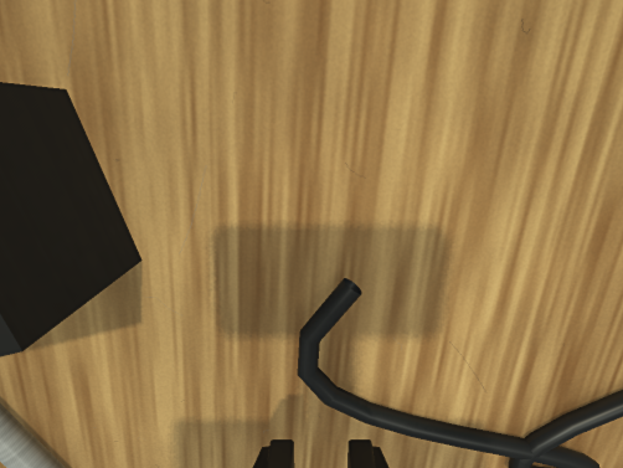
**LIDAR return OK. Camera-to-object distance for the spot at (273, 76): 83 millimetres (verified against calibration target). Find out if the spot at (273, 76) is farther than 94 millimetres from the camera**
no

